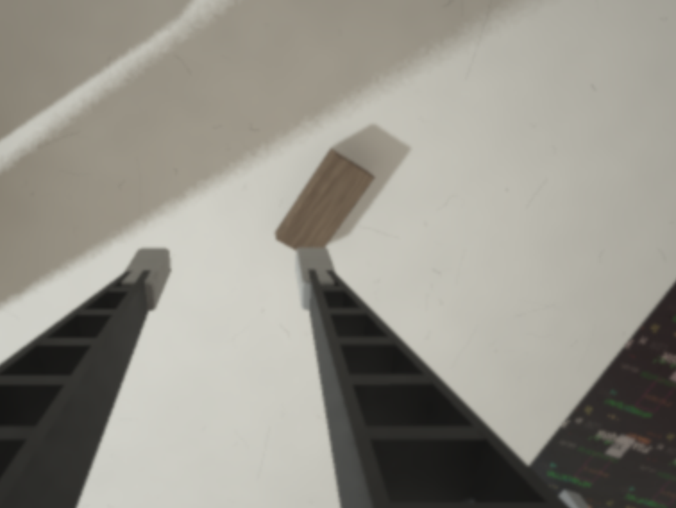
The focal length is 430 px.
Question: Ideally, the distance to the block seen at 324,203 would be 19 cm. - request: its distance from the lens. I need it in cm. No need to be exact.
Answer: 25

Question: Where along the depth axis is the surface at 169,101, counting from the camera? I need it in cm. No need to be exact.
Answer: 23

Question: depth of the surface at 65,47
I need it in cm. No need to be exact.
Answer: 20

